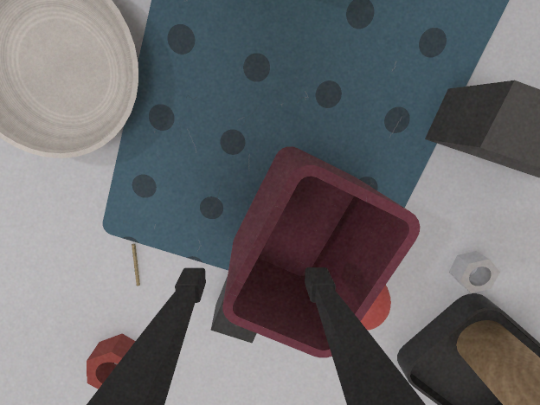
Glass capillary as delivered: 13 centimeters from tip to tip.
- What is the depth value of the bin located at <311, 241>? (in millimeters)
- ~224mm
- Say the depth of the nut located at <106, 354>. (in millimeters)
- ~227mm
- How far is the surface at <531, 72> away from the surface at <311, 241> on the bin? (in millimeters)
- ~183mm
